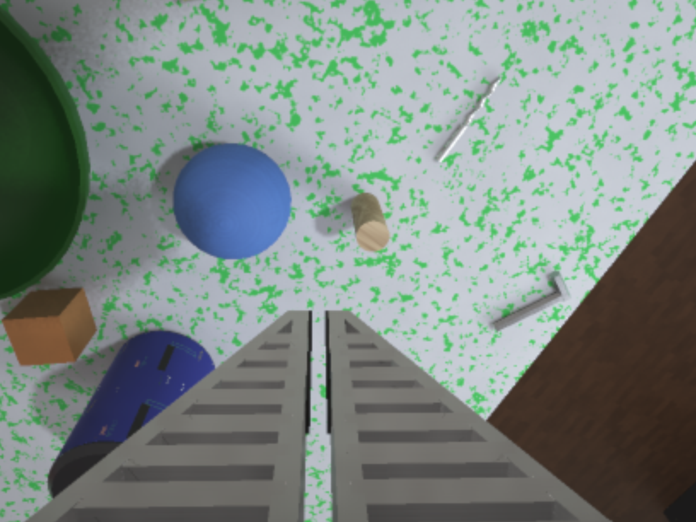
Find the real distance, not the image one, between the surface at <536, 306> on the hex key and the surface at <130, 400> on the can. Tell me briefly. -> About 27.7 centimeters.
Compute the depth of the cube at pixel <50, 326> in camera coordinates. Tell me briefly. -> Roughly 31 centimeters from the viewpoint.
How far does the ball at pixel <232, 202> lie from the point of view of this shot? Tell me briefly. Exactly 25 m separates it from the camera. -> 25 m can't be right. It looks like about 25 centimeters.
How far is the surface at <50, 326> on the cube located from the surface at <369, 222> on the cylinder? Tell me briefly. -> About 21.3 centimeters, straight-line.
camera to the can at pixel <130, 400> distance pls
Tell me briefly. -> Depth: 29.2 centimeters.
